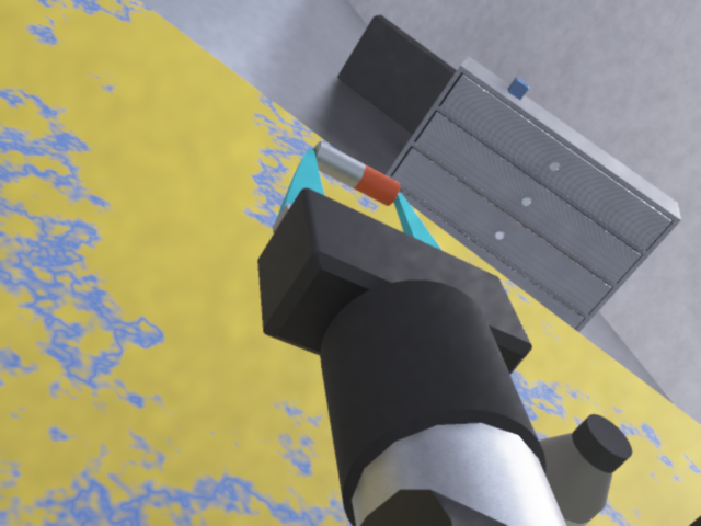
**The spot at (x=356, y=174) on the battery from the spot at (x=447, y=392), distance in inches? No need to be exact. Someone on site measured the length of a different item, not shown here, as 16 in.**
8

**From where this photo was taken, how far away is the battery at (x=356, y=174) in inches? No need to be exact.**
18

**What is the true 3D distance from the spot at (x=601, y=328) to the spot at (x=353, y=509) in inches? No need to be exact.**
125

